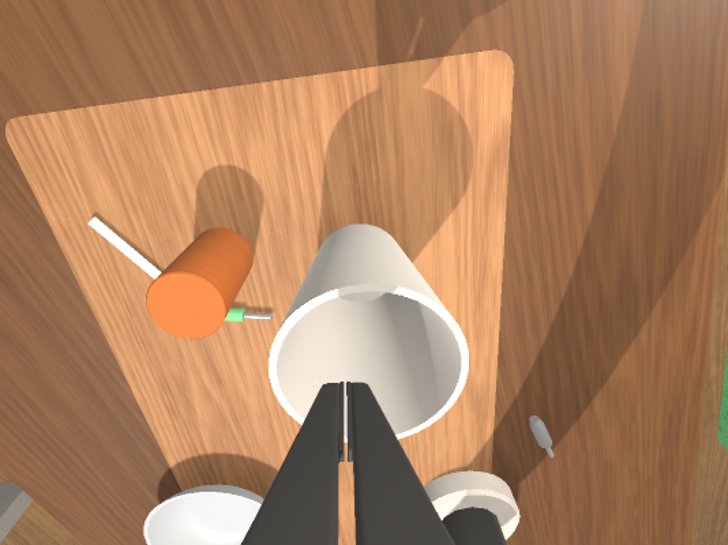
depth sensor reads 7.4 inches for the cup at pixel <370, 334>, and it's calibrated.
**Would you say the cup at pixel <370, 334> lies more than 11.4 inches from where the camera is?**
no

